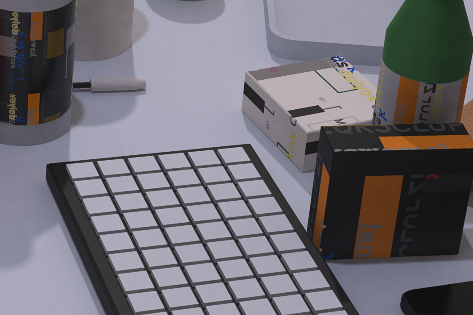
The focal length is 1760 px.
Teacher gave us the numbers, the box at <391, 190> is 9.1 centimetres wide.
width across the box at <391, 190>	9.1 centimetres
